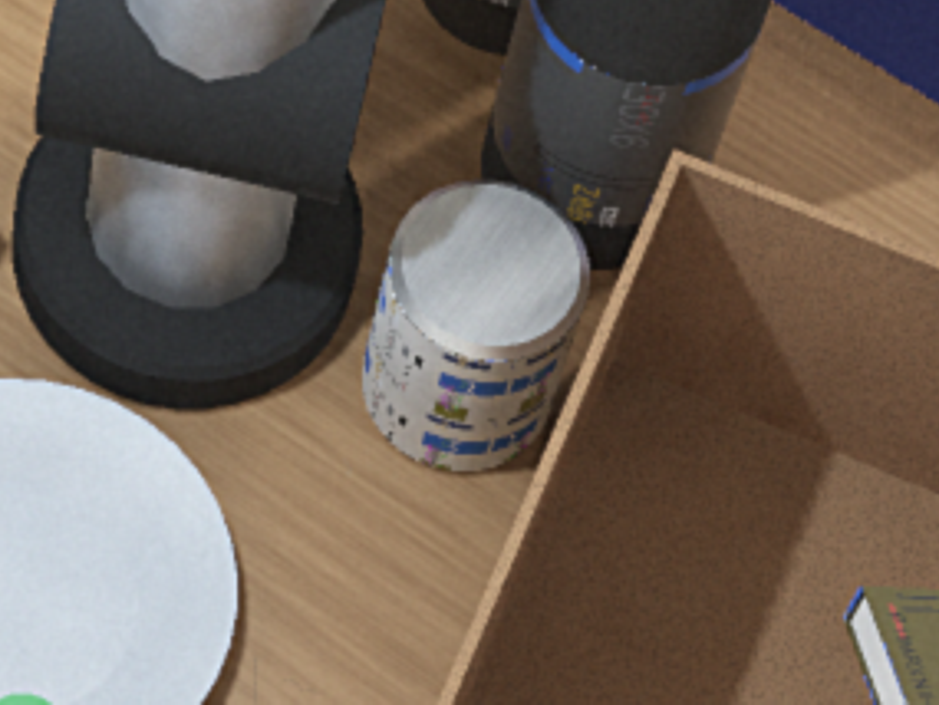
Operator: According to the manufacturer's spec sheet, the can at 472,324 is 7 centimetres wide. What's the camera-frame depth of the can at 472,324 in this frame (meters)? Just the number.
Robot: 1.69
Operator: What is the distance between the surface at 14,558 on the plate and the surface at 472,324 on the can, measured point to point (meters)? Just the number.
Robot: 0.2
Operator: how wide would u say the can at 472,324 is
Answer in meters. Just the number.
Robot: 0.07
